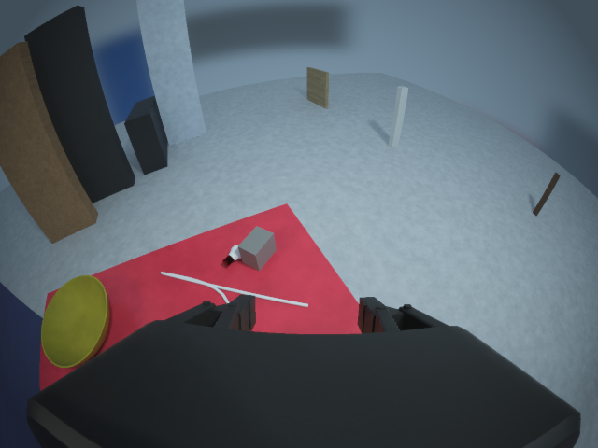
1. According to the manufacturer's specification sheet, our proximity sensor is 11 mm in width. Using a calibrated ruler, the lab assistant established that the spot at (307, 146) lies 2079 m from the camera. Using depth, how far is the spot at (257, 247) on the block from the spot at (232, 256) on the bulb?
50 mm
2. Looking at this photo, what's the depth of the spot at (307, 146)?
About 2079 mm, going by the photo. Is 2079 m a typo?
